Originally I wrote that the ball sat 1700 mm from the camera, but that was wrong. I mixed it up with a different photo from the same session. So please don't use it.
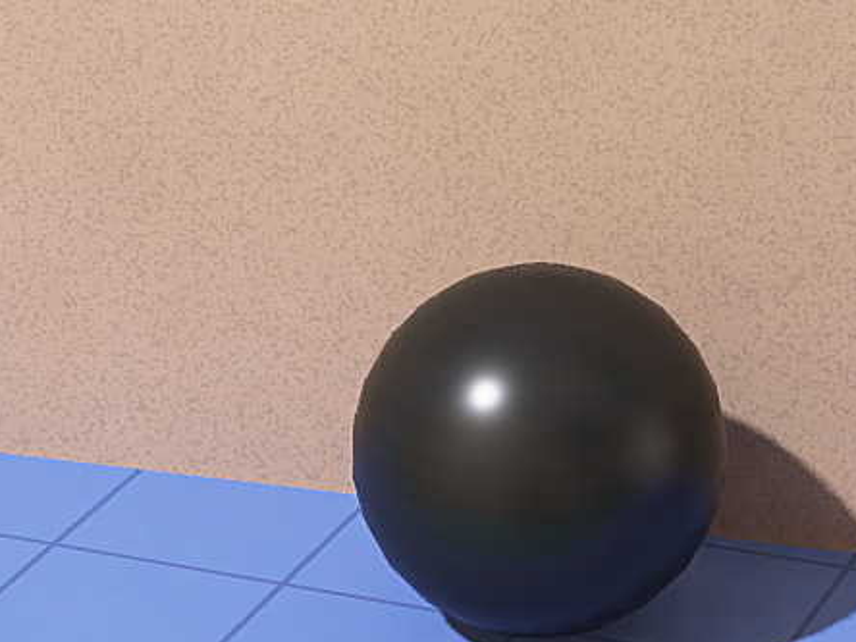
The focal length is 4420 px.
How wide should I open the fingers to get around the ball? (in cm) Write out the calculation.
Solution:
Depth ≈ 65.8 cm
Edge pixels: (353, 450), (725, 450)
Apparent span = 725 − 353 = 372 px
Real span = depth × apparent span ÷ focal length = 65.8 × 372 ÷ 4420 = 5.5 cm
